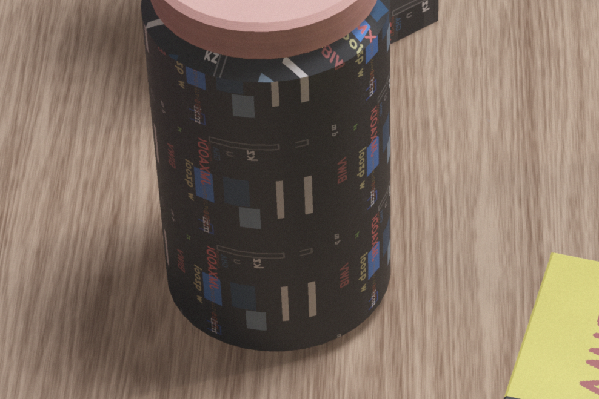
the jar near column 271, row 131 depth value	75.6 centimetres
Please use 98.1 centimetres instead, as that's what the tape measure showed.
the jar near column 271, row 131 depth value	98.1 centimetres
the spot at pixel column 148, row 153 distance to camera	118.5 centimetres
